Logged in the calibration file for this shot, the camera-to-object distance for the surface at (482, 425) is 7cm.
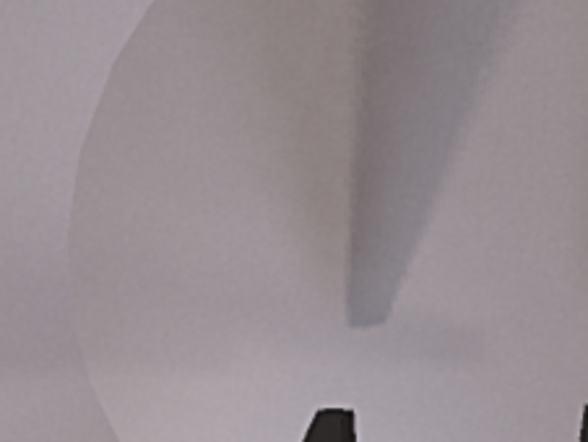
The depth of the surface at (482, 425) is 7cm.
